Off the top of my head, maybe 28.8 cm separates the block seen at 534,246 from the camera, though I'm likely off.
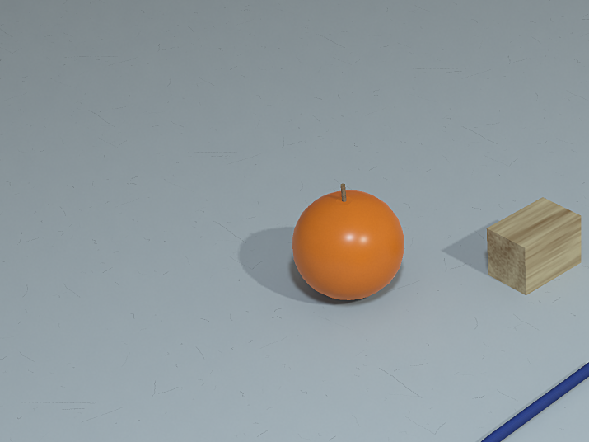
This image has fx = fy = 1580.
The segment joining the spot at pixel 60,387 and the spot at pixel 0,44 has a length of 44.6 cm.
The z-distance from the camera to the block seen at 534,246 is 85.5 cm.
